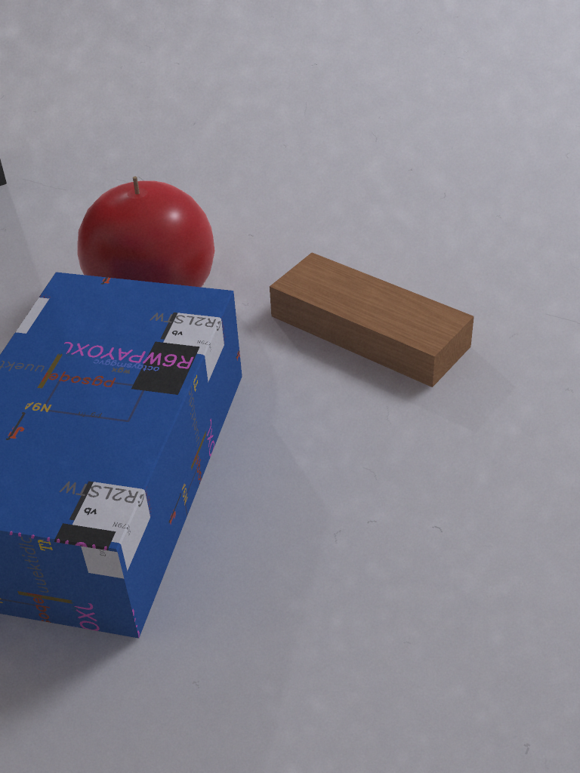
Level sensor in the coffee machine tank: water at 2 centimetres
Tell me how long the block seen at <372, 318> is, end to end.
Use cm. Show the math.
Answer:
Depth ≈ 57.7 cm
Endpoints: (276, 280), (462, 355)
Apparent span = √((462 − 276)² + (355 − 280)²) = 201 px
Focal length ≈ 1000 px
True span = depth × apparent span ÷ focal length = 57.7 × 201 ÷ 1000 = 11.6 cm
